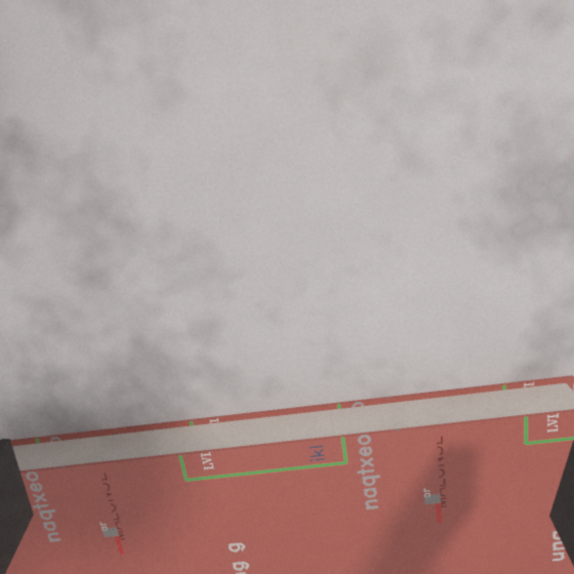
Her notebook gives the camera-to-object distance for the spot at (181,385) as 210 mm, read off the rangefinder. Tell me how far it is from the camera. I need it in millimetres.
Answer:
210 mm
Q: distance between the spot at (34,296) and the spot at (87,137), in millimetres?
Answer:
around 60 mm
